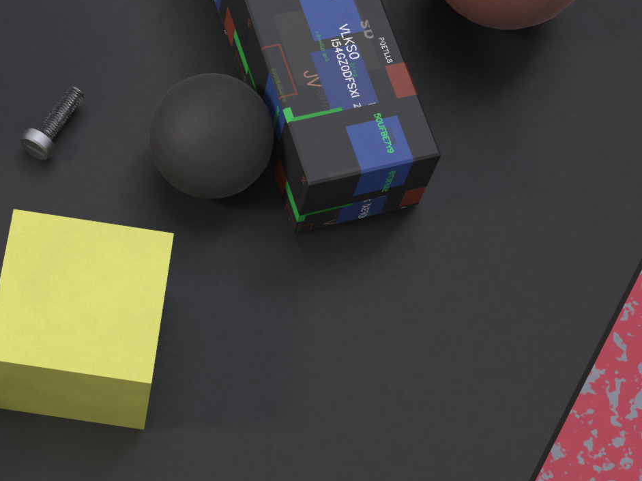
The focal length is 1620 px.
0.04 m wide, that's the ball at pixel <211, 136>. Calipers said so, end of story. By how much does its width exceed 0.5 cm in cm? 3.5
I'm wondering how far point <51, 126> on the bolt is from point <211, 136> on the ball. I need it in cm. 6.2
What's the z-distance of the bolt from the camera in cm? 54.3
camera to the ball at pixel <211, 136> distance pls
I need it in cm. 51.2
